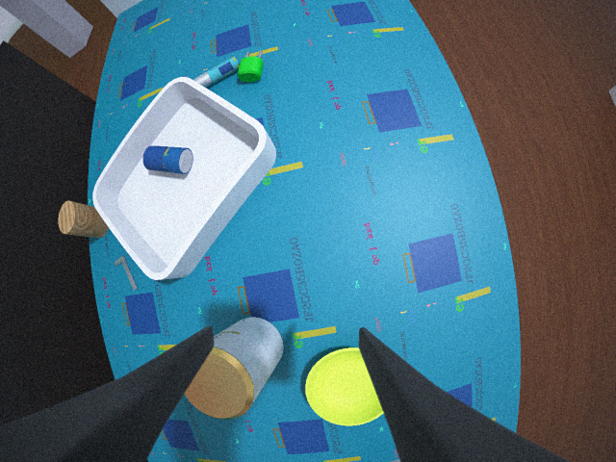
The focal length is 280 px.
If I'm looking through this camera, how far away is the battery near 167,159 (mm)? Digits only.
297
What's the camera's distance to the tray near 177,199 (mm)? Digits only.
325
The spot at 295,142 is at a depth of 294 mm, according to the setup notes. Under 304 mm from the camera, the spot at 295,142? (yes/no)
yes
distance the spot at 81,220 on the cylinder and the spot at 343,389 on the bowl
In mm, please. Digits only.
366
